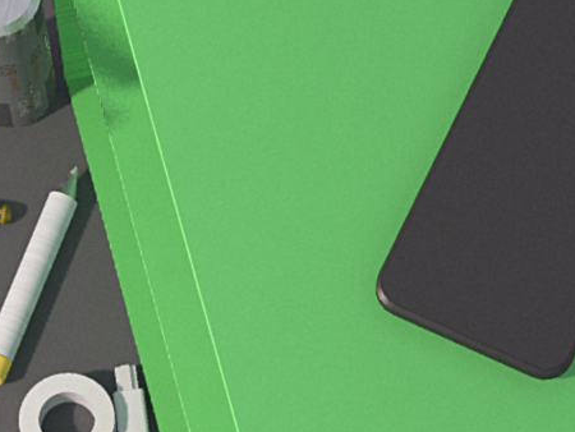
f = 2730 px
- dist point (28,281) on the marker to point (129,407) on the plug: 9.4 centimetres.
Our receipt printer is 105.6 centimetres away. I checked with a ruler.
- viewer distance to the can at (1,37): 149.7 centimetres.
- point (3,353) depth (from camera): 154.9 centimetres.
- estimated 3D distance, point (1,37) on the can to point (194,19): 51.3 centimetres.
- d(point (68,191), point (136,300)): 7.7 centimetres.
